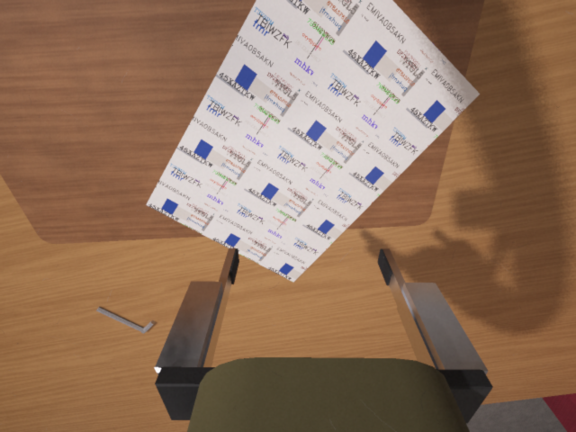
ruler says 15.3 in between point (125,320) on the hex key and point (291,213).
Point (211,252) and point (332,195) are 8.5 in apart.
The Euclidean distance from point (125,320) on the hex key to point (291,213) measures 15.3 in.
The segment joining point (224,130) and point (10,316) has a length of 21.9 in.
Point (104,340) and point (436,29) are 29.6 in apart.
